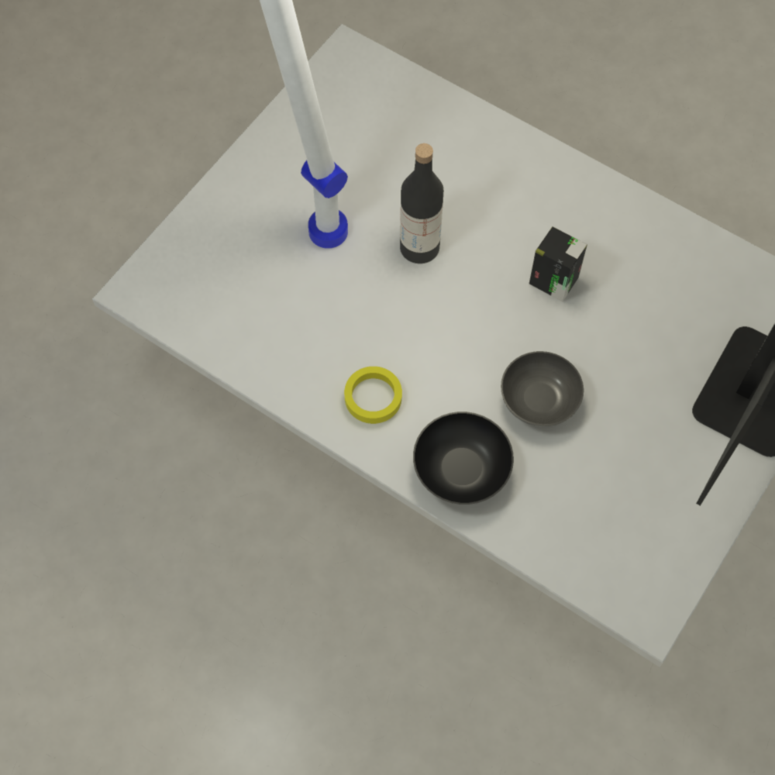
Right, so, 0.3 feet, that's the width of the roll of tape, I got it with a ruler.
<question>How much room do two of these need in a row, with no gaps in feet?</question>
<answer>0.6</answer>
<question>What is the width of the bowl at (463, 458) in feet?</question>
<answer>0.5</answer>
